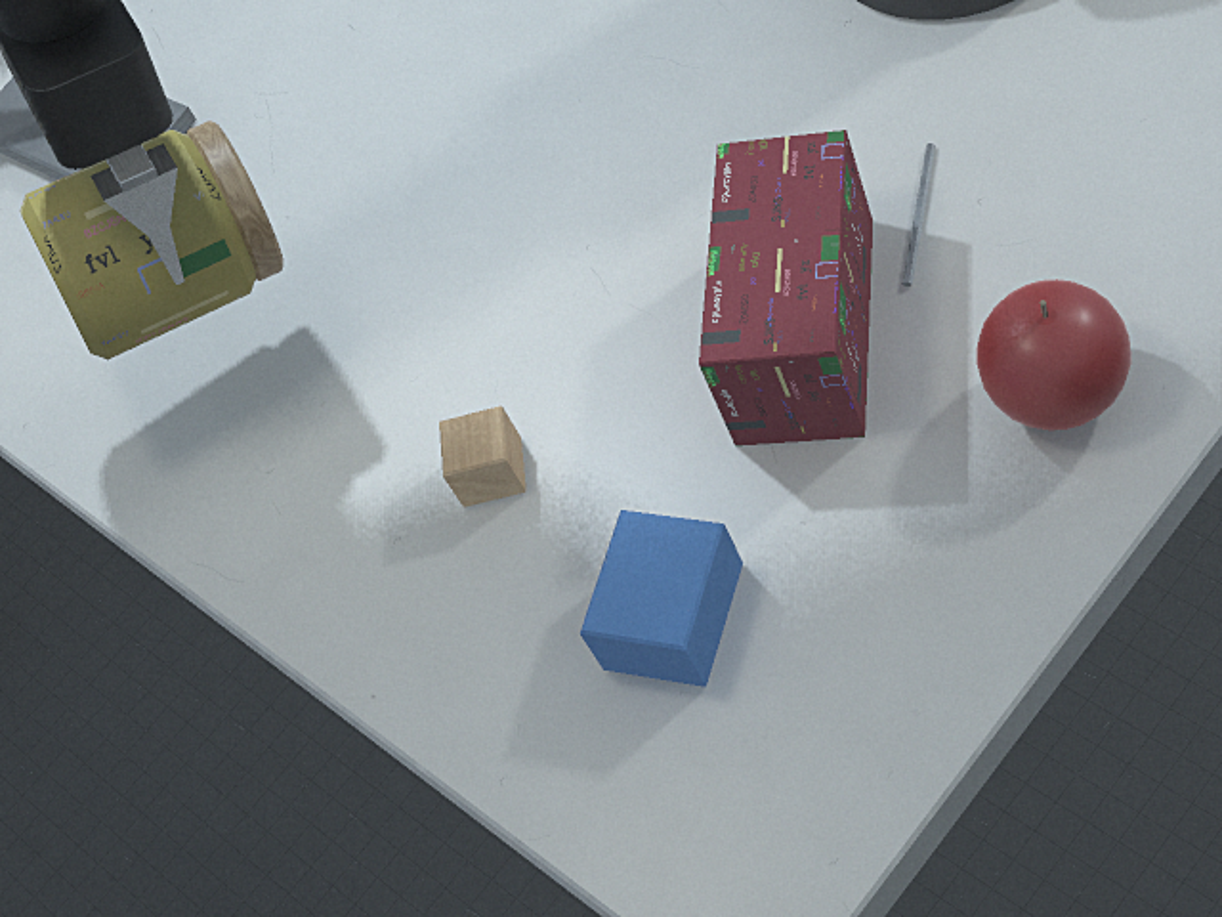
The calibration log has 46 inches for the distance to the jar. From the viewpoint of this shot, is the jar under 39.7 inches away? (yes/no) No.
